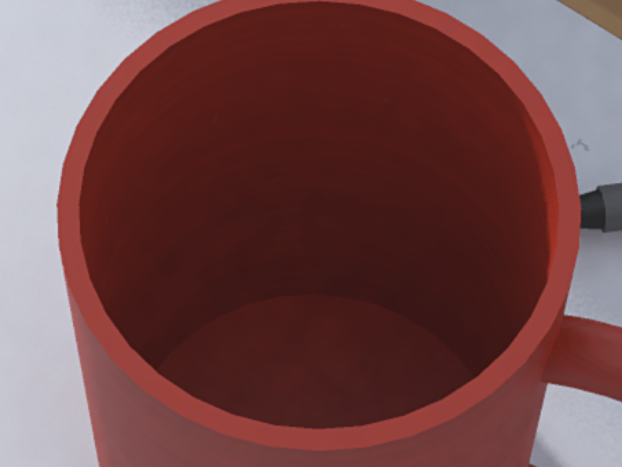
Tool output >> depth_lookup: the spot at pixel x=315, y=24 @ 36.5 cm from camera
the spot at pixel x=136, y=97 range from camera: 35.9 cm
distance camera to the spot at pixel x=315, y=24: 36.5 cm
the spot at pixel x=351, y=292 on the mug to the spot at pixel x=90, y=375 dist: 9.4 cm
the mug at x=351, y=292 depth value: 44.4 cm
